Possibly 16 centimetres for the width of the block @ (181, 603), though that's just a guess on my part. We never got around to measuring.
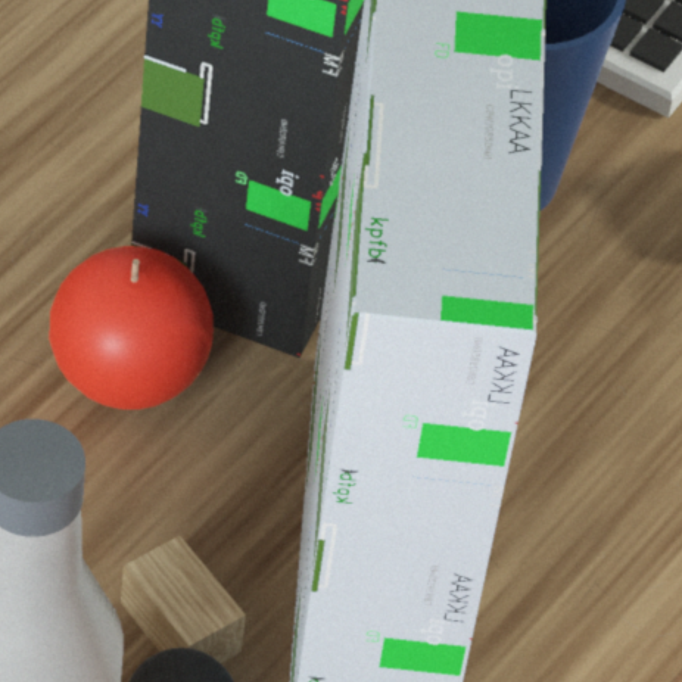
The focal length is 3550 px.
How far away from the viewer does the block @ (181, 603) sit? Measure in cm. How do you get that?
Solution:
Actual span ≈ 3.1 cm
Opposite edges: (149, 635), (216, 580)
Span in the image = √((216 − 149)² + (635 − 580)²) = 87 px
Distance = focal length × actual span / span in the image = 3550 × 3.1 / 87 = 126.5 cm
